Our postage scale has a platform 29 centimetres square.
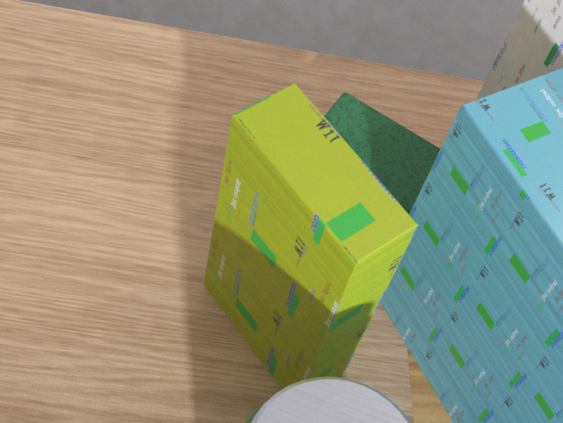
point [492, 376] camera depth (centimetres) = 55.4
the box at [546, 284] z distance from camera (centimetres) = 47.6
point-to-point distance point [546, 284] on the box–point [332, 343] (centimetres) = 12.5
